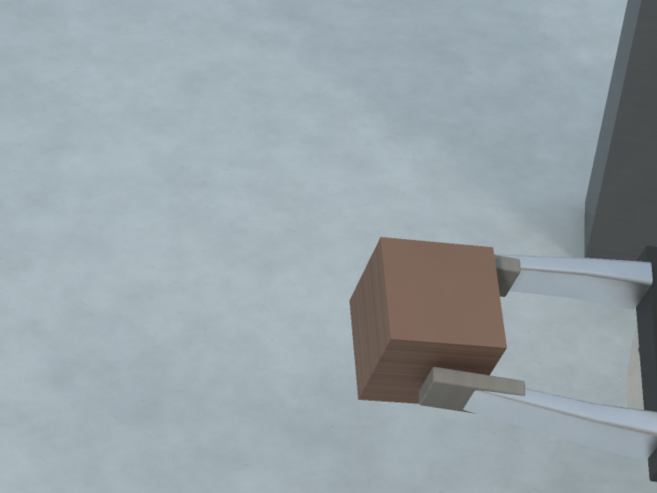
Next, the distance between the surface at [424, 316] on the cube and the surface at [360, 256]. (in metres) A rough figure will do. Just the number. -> 1.7
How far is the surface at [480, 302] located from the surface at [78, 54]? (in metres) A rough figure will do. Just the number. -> 2.07
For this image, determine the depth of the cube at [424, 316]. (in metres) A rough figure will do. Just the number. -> 0.81
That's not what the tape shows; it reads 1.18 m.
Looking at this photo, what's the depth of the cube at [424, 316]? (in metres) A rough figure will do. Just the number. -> 1.18
